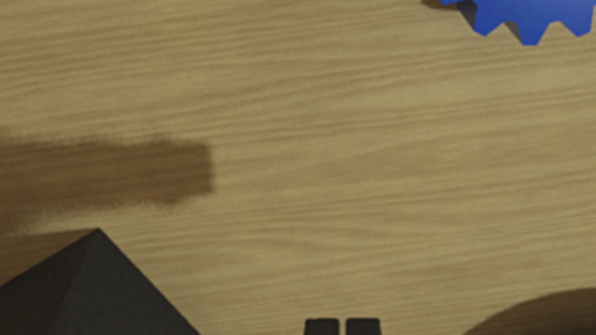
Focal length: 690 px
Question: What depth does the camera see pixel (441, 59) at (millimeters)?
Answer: That's 184 millimeters.

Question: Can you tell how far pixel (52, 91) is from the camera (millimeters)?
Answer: About 190 millimeters.

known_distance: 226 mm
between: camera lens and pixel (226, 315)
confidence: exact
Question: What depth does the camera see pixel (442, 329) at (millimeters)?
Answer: It's 228 millimeters away.

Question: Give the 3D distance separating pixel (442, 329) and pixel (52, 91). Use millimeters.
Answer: I get 141 millimeters.

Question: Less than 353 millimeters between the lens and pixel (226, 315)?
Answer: yes

